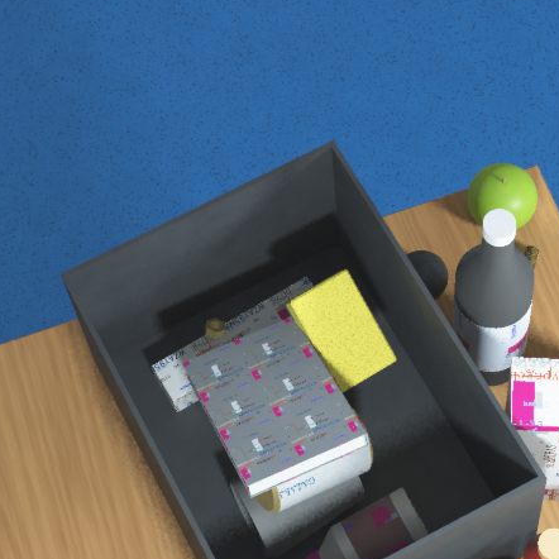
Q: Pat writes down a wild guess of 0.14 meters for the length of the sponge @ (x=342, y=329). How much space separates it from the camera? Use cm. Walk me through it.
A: True span ≈ 10.3 cm
Endpoints: (315, 286), (367, 377)
Span in the image = √((367 − 315)² + (377 − 286)²) = 105 px
Focal length ≈ 1870 px
Depth = focal length × true span ÷ span in the image = 1870 × 10.3 ÷ 105 = 183.4 cm
